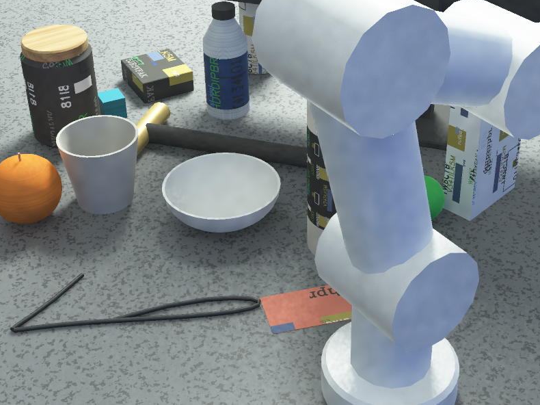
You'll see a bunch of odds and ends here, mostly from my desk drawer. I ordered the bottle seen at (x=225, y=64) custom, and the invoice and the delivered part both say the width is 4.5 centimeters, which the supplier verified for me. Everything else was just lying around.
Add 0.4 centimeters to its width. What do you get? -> 4.9 centimeters.
